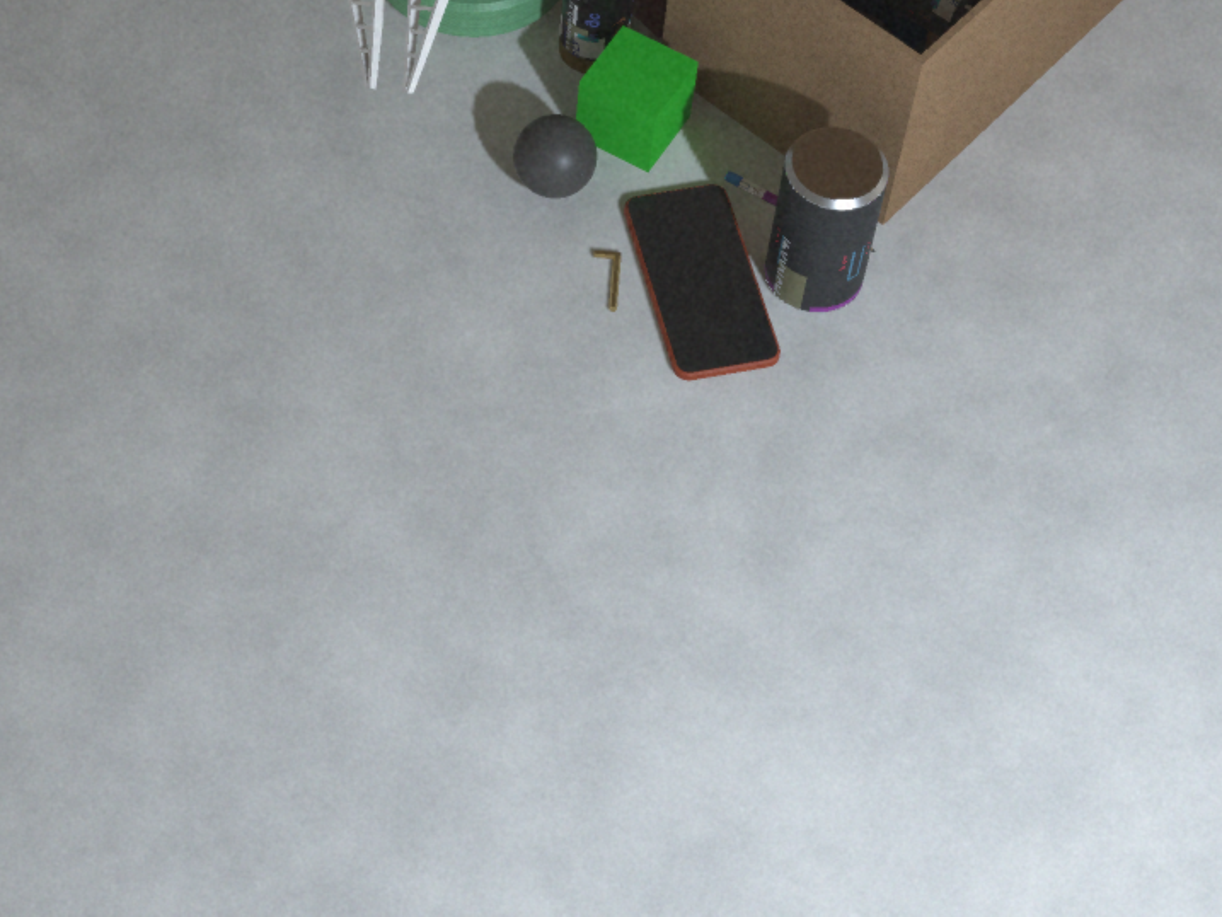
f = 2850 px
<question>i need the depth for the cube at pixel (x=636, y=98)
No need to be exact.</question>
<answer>approximately 1.9 m</answer>
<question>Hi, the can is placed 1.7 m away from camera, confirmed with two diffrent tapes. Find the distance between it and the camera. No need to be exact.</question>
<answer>1.7 m</answer>
